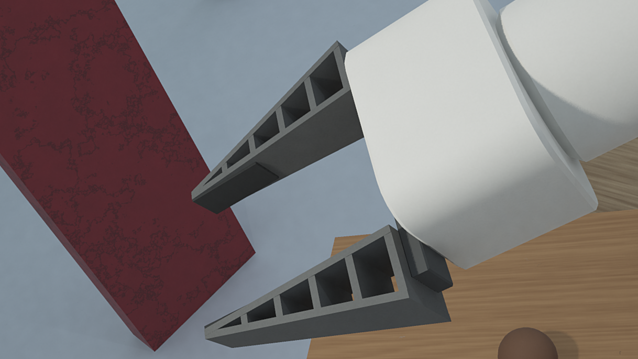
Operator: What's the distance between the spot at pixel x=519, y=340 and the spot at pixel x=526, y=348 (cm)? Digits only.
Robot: 0.7
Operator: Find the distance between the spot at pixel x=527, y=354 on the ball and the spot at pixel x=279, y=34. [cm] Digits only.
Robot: 273.2
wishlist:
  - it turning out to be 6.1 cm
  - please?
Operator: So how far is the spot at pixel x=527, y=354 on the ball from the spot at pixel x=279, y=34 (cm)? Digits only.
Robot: 273.2
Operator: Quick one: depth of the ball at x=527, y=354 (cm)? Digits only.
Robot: 47.8
